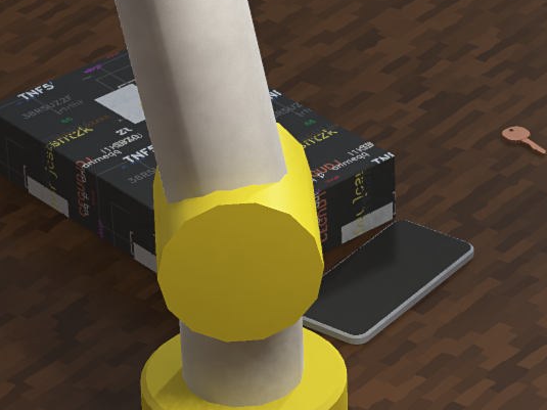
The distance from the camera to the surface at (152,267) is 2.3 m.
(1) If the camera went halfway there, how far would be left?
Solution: 1.15 m.
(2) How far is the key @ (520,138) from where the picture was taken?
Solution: 2.45 m.
